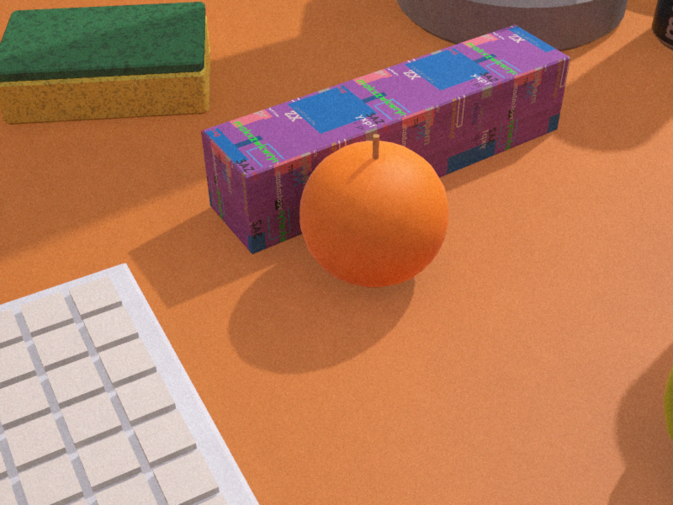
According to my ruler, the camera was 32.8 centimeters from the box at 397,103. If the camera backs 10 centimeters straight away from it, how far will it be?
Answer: 42.8 centimeters
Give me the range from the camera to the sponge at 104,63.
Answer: 36.9 centimeters
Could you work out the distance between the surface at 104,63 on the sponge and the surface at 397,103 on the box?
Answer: 12.6 centimeters
